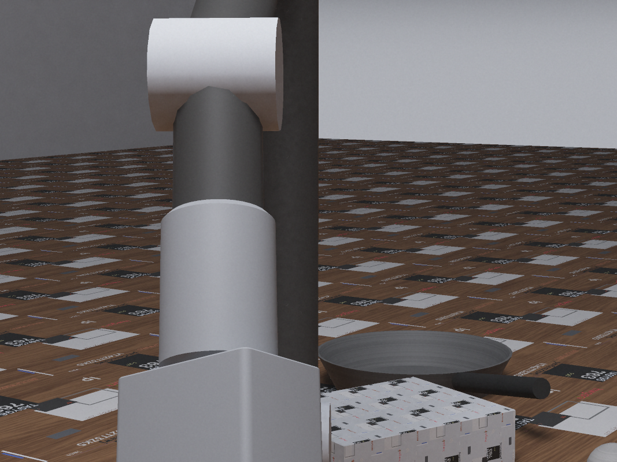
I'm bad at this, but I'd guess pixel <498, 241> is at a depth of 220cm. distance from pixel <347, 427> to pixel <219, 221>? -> I get 68.8cm.
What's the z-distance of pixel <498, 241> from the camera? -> Close to 281cm.
